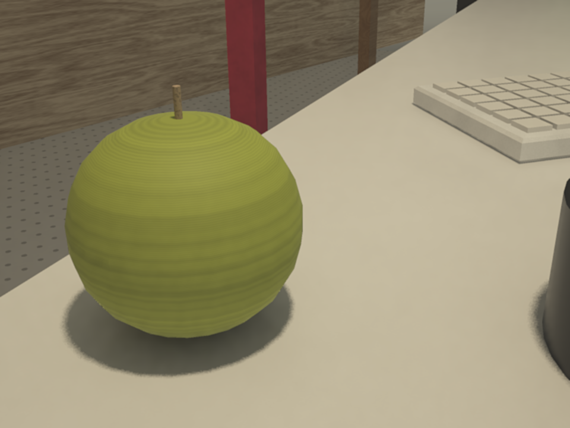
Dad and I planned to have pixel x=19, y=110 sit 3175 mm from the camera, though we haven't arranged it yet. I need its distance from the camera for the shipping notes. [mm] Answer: about 2781 mm
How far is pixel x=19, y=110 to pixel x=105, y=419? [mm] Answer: about 2826 mm
